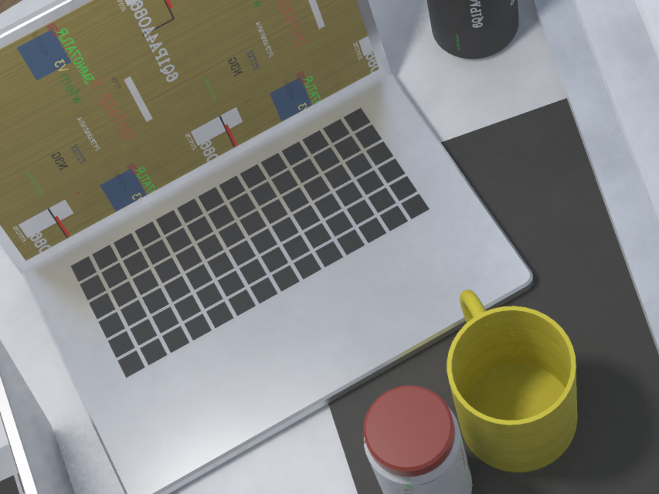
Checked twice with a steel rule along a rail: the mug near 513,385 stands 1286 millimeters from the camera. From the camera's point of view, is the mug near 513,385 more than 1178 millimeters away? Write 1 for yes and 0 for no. 1
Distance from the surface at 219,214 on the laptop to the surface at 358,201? 142 millimeters
